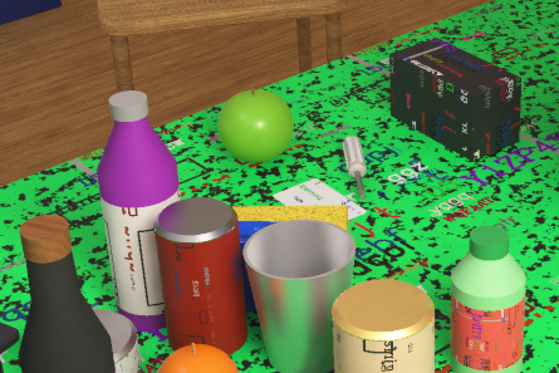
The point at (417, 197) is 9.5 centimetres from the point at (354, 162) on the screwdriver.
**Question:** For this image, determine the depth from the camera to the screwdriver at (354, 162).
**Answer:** About 162.6 centimetres.

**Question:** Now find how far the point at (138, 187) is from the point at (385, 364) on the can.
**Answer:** About 32.2 centimetres.

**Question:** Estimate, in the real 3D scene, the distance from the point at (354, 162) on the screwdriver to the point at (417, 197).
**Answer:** 9.5 centimetres.

